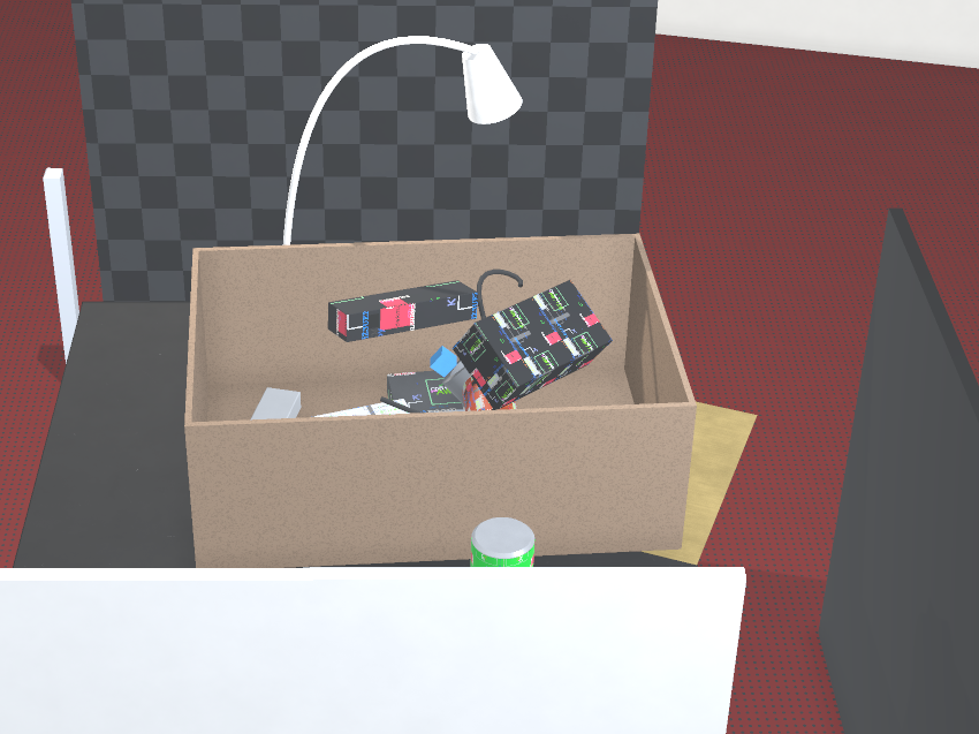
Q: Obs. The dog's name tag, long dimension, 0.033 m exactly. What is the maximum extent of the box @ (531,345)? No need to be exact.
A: 0.2 m
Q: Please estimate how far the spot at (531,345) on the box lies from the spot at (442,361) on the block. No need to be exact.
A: 0.2 m
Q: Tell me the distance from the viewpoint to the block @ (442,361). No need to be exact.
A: 2.5 m
